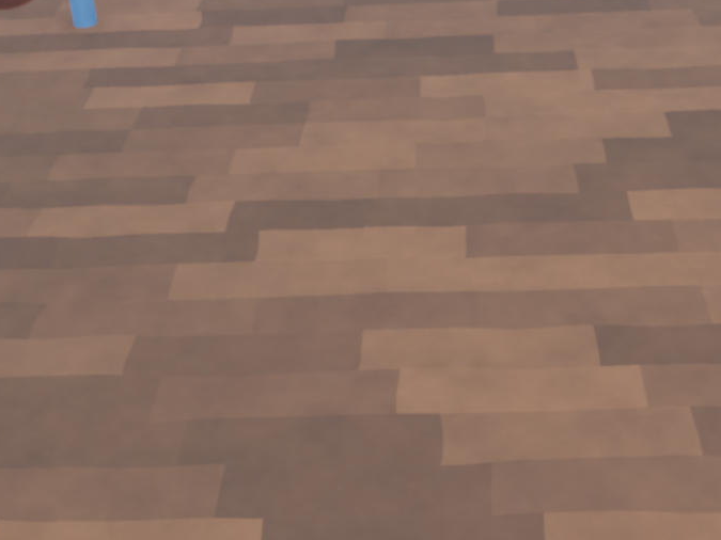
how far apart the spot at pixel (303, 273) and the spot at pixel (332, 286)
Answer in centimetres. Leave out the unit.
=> 3.3
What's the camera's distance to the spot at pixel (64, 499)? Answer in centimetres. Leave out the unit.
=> 93
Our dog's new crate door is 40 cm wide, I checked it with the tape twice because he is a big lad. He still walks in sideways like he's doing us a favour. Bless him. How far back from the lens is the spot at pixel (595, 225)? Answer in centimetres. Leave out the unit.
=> 119.2
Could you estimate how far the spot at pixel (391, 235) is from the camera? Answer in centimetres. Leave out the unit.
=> 120.1
